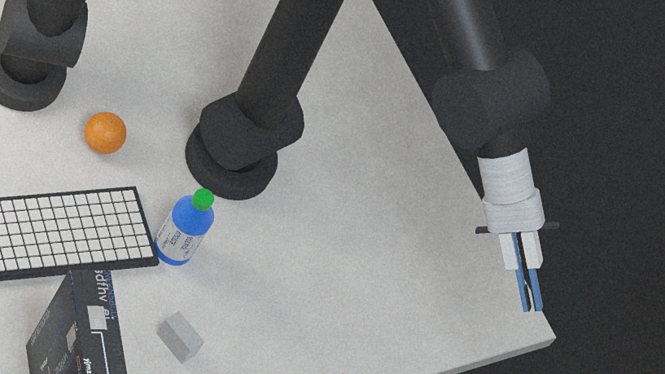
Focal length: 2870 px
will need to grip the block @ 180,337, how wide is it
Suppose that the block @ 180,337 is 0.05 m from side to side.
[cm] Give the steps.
Physical size ≈ 5.0 cm, as given
So the width is 5.0 cm.
